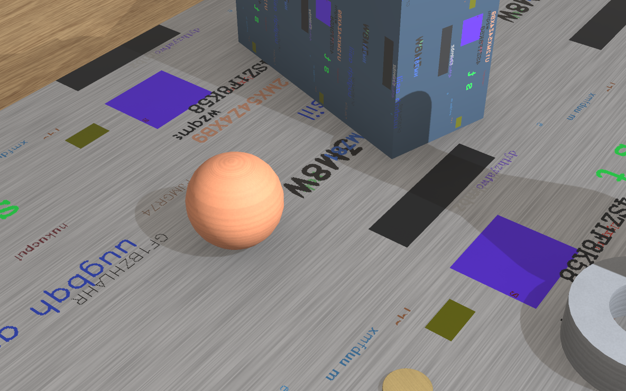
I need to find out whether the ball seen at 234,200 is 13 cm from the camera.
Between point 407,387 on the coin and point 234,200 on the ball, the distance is 10.3 cm.
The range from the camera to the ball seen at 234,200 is 36 cm.
